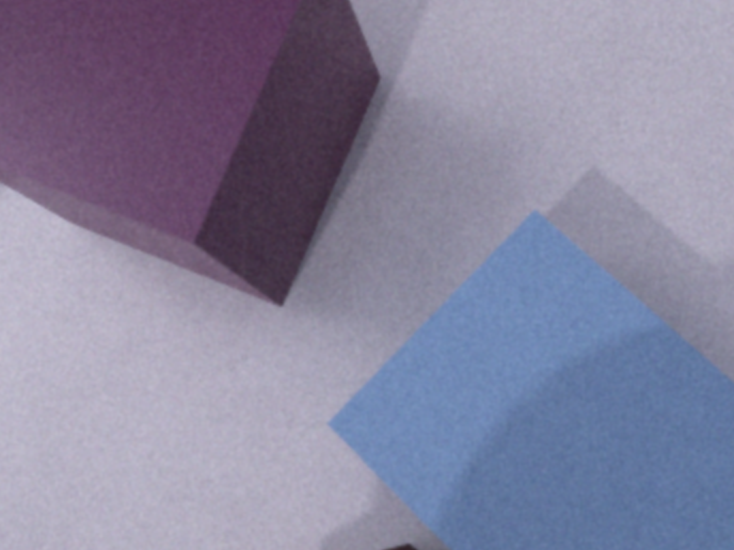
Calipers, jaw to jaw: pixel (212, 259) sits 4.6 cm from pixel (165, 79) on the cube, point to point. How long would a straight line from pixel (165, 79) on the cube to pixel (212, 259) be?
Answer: 4.6 cm
